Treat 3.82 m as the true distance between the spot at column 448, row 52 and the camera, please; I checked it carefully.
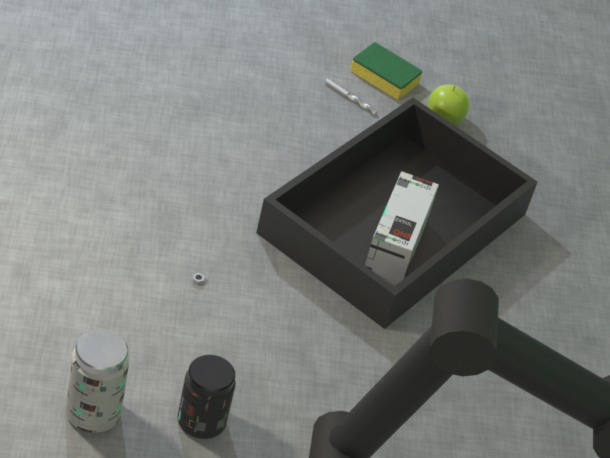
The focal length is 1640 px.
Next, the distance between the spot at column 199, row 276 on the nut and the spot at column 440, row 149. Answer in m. It comes to 0.66 m.
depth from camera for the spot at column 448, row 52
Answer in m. 3.82 m.
